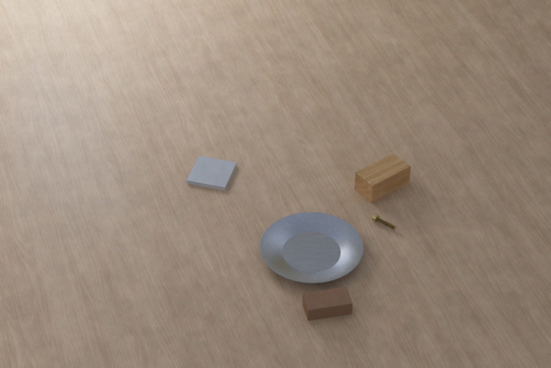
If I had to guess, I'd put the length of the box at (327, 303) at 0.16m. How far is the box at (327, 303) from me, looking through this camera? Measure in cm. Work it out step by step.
True size ≈ 8.7 cm
Edge pixels: (303, 307), (351, 300)
Size in pixels = sqrt((351 - 303)^2 + (307 - 300)^2) = 49 px
Focal length ≈ 1370 px
Distance from the camera = focal length * true size / size in pixels = 1370 * 8.7 / 49 = 243.2 cm
